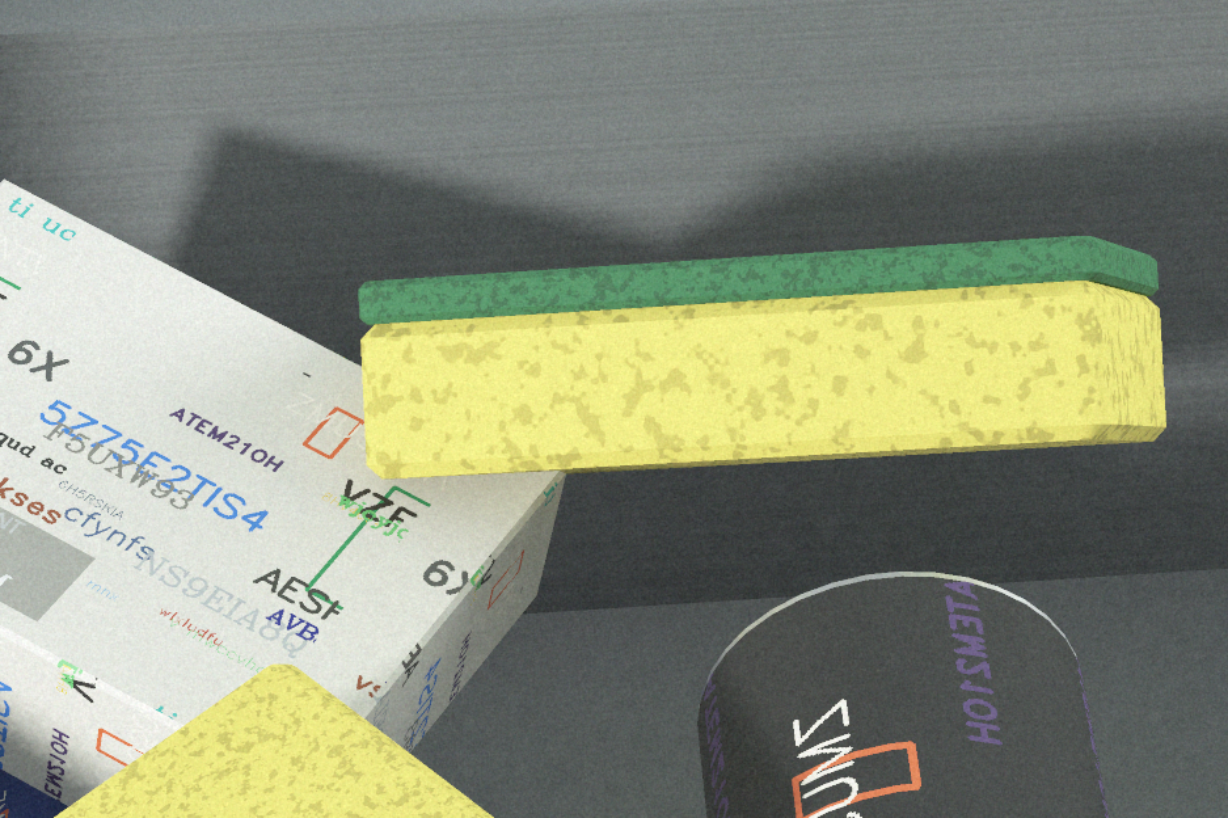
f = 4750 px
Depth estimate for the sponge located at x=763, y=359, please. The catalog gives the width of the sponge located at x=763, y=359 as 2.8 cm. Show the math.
Physical size = 2.8 cm, as given
Endpoints: (756, 257), (767, 461)
Apparent size = sqrt((767 - 756)**2 + (461 - 257)**2) = 204 px
Distance from the camera = focal length * physical size / apparent size = 4750 * 2.8 / 204 = 65.2 cm
